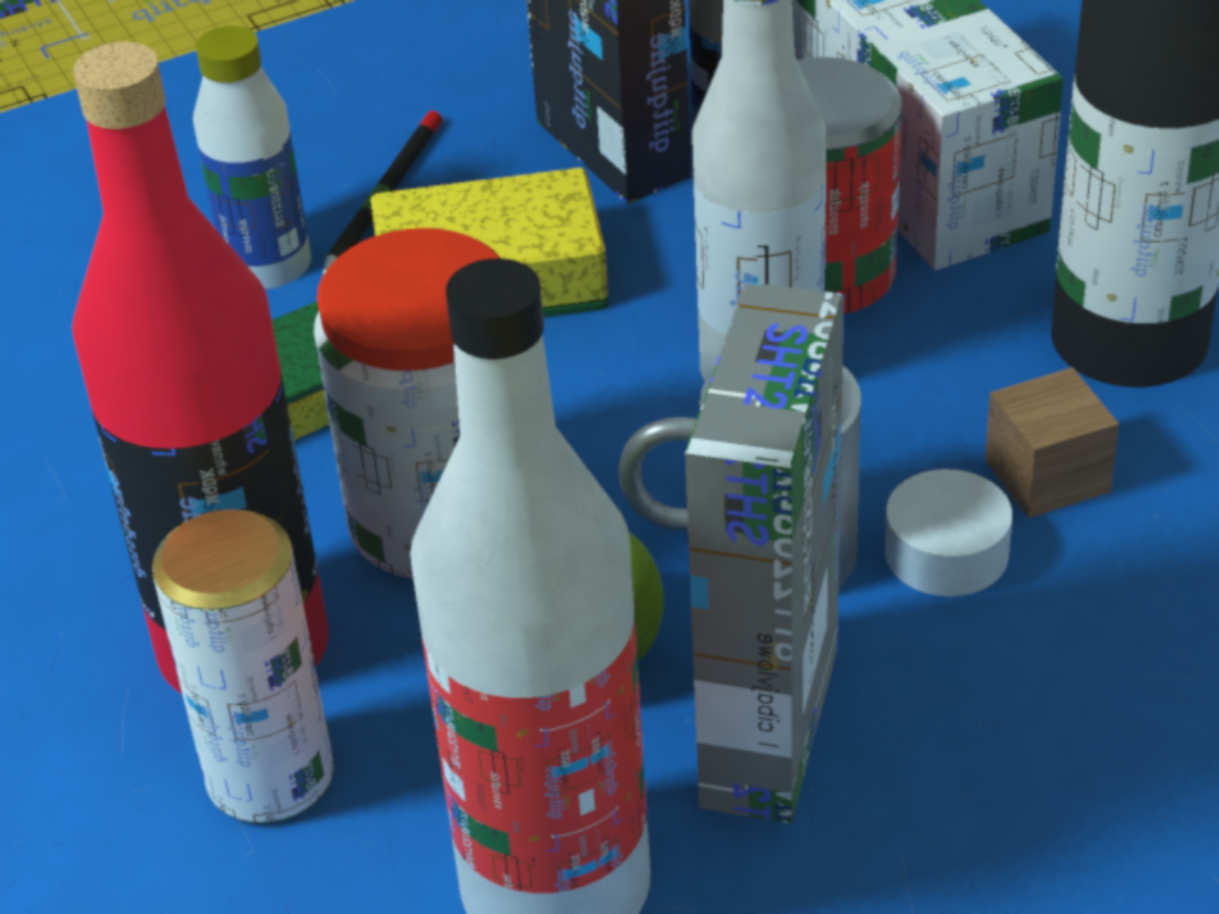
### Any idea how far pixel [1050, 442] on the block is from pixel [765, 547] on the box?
246 mm

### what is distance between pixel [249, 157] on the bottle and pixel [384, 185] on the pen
116 mm

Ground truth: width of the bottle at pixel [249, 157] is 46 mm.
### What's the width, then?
46 mm

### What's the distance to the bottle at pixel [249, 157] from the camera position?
1220 mm

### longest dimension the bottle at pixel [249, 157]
140 mm

